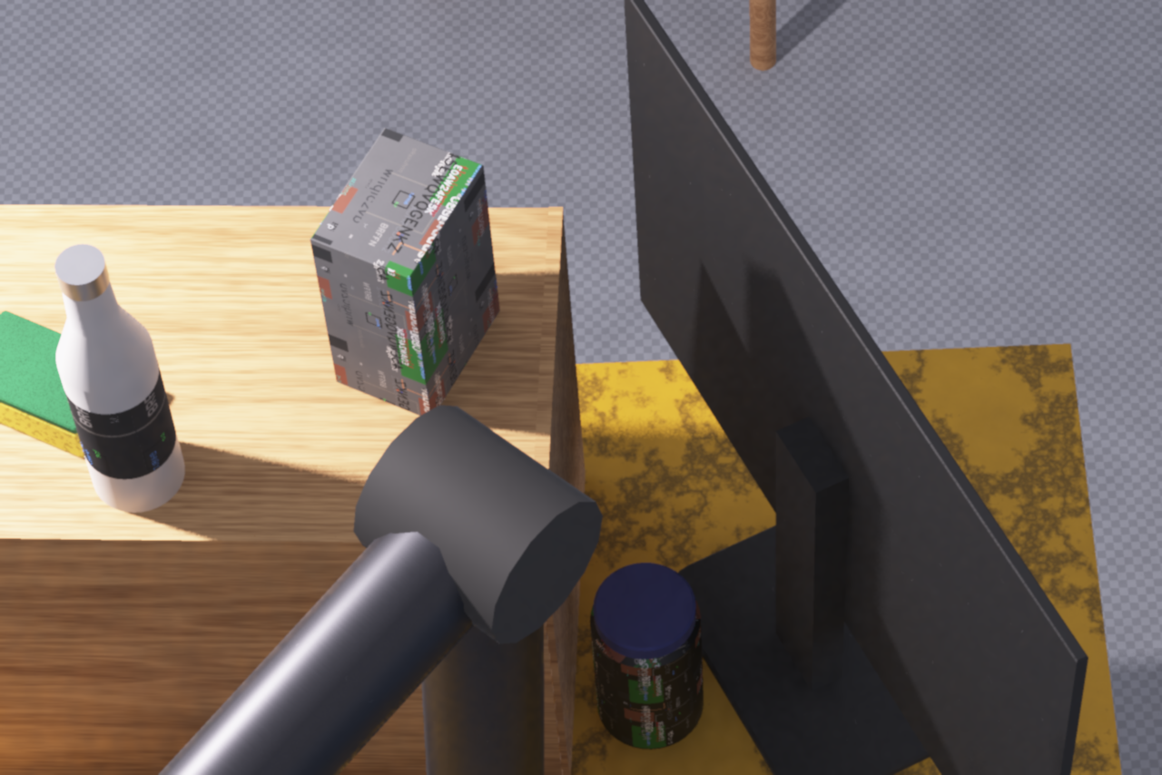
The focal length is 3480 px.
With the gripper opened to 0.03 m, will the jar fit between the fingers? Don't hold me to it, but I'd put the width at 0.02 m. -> no
